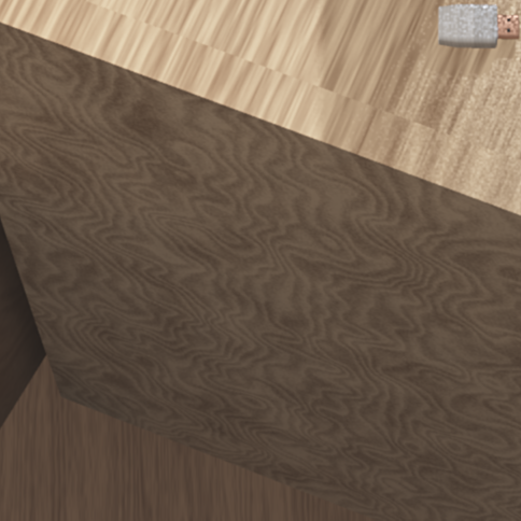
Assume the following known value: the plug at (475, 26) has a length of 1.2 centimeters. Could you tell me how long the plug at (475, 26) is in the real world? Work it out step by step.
Real size ≈ 1.2 cm (your figure)
So the length is 1.2 cm.
